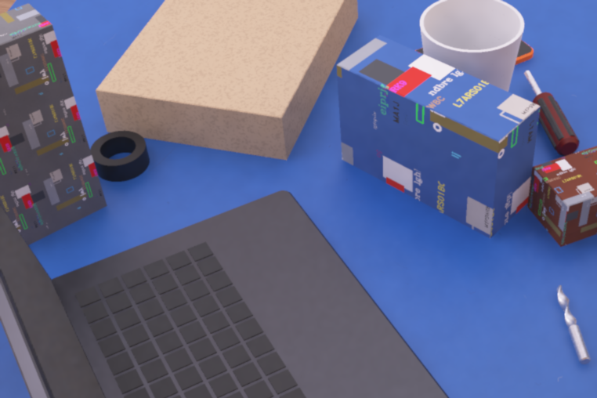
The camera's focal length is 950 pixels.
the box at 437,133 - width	4.6 in
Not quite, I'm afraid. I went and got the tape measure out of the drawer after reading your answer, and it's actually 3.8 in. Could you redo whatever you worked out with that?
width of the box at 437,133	3.8 in
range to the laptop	22.4 in
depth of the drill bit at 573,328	23.3 in
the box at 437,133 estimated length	5.8 in
